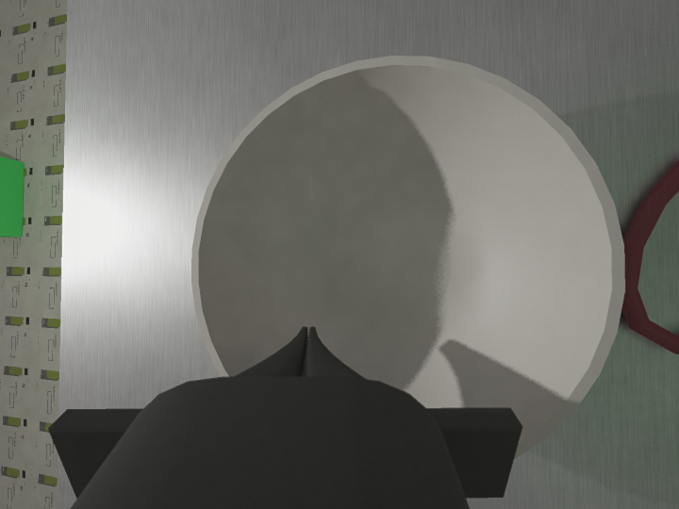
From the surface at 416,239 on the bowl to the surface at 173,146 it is 141 millimetres.
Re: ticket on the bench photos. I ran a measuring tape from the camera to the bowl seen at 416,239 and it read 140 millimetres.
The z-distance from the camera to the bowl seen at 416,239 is 140 millimetres.
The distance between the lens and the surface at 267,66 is 164 millimetres.
